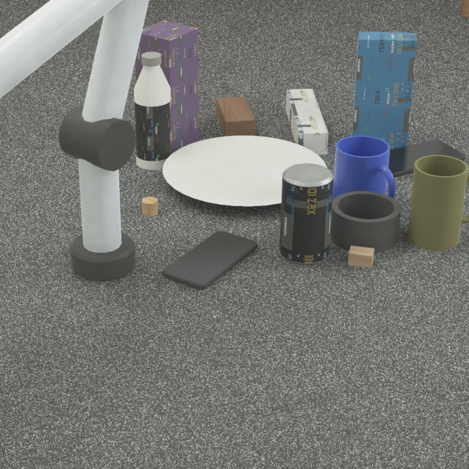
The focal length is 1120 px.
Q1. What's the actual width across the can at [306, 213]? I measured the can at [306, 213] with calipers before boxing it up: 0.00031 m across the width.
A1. That 0.00031 m doesn't fit this picture. I'd estimate 0.06 m.

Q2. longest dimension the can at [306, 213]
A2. 0.13 m.

